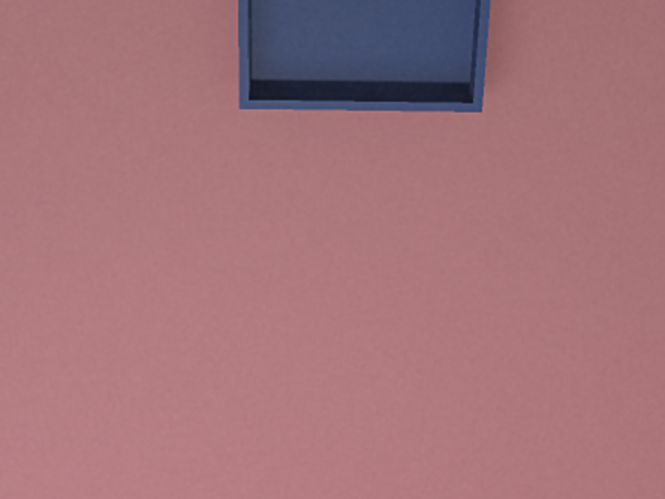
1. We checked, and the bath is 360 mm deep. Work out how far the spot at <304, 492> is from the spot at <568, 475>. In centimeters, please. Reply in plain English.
My estimate is 10.3 centimetres.
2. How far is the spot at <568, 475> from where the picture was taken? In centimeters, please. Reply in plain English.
Depth: 47.6 centimetres.
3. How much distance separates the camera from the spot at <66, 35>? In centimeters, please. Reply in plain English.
Depth: 39.8 centimetres.
